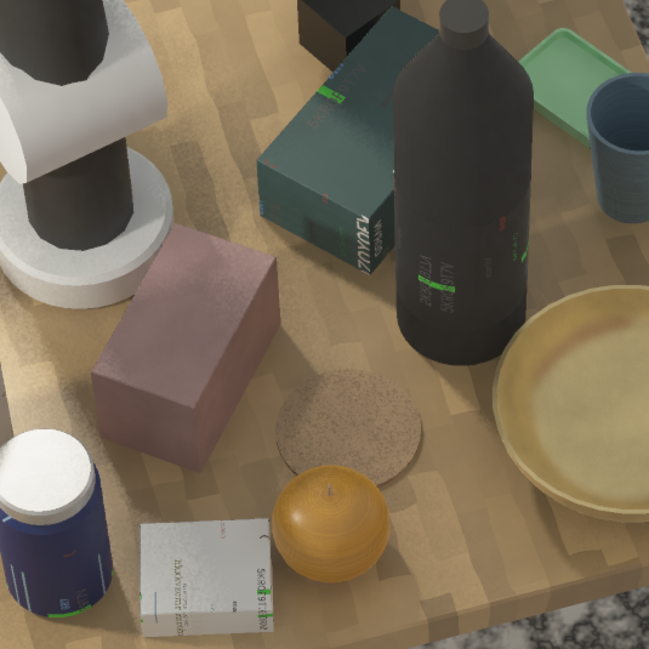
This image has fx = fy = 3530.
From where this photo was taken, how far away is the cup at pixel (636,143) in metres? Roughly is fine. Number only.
2.4
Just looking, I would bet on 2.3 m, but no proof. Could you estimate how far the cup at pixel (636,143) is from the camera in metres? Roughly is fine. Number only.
2.4
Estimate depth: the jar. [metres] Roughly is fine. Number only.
2.2
